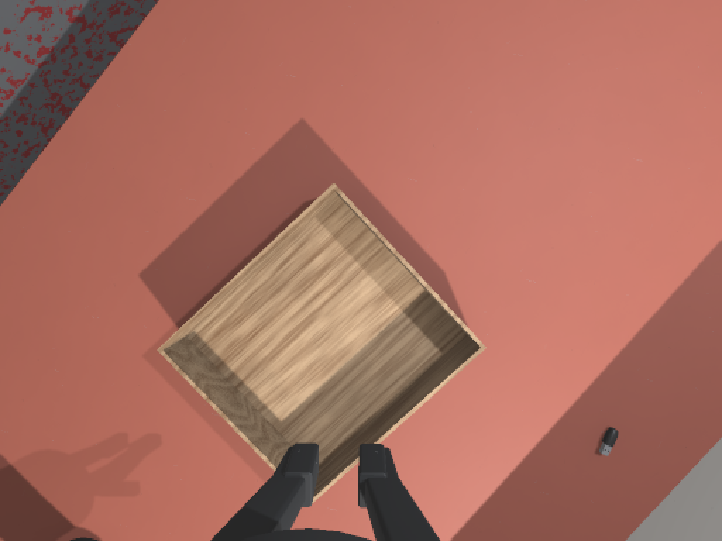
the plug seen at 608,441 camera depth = 47 cm
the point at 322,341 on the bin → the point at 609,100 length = 41.2 cm
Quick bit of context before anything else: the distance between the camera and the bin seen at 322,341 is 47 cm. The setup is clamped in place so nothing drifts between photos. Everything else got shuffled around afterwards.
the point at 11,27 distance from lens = 48.4 cm
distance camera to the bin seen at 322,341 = 47 cm
